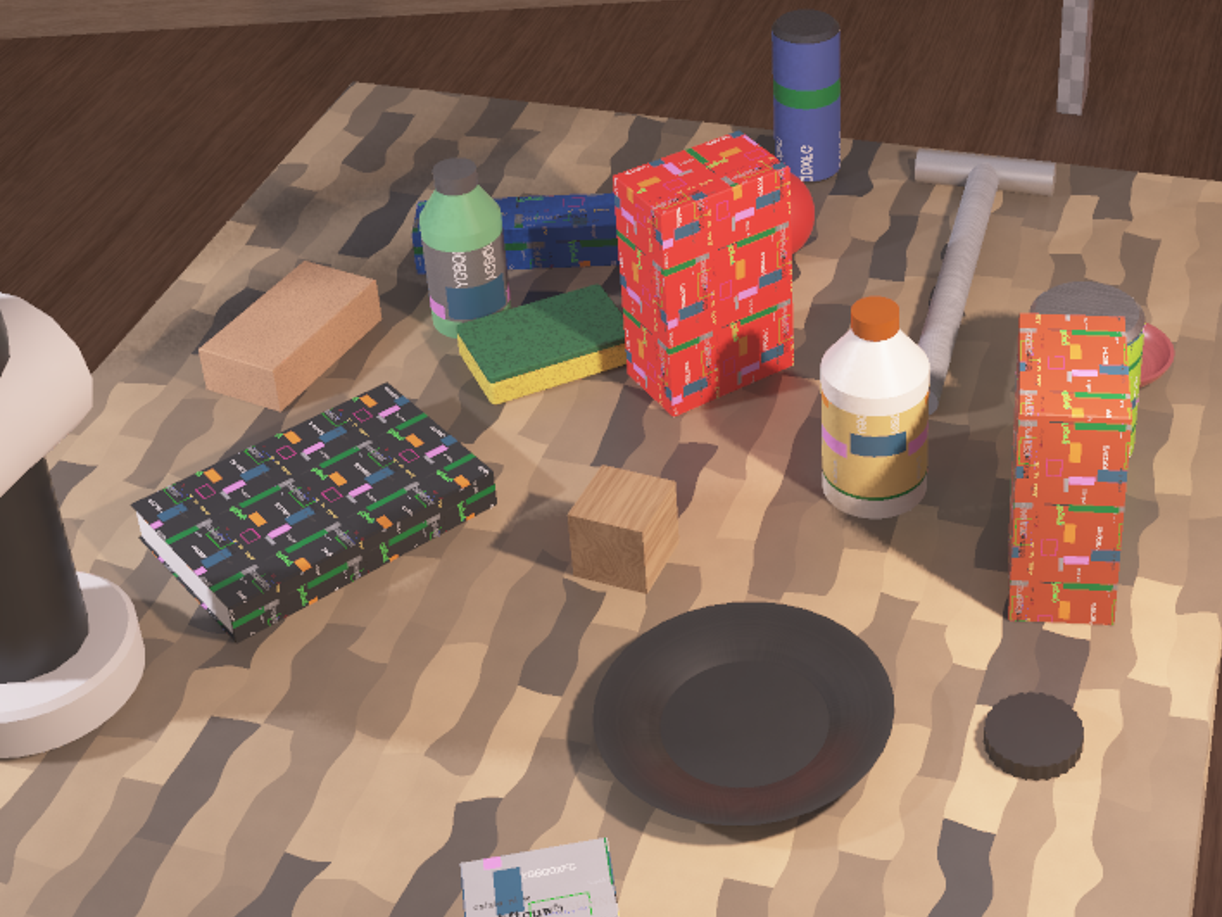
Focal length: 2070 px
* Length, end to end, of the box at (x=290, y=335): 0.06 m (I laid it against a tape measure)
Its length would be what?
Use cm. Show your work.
Actual size ≈ 6.0 cm (given)
Answer: 6.0 cm
